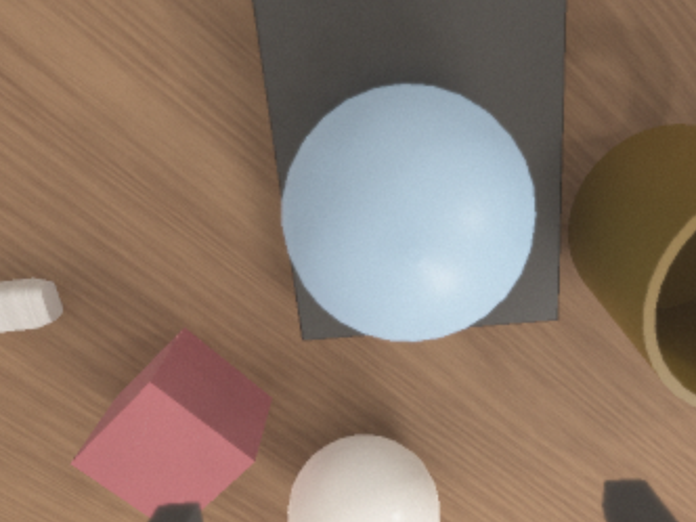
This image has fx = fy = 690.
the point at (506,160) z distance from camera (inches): 6
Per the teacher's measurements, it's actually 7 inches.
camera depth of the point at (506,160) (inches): 7
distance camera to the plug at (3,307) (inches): 11
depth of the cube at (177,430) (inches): 10
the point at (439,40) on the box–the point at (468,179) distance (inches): 3
